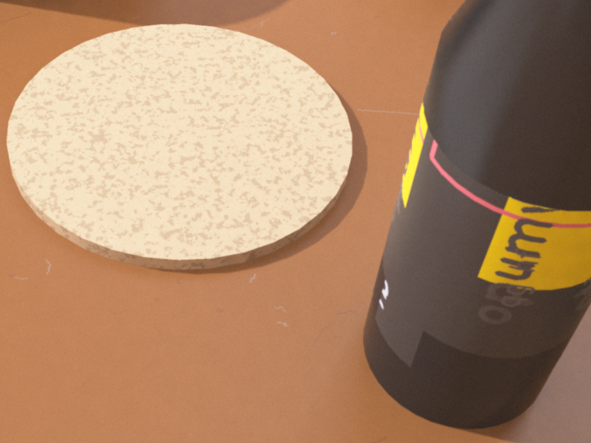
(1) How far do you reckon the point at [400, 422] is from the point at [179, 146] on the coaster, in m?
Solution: 0.098 metres.
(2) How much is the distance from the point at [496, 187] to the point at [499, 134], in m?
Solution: 0.011 metres.
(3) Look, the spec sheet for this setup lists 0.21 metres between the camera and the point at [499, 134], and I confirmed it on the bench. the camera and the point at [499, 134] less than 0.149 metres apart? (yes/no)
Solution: No.
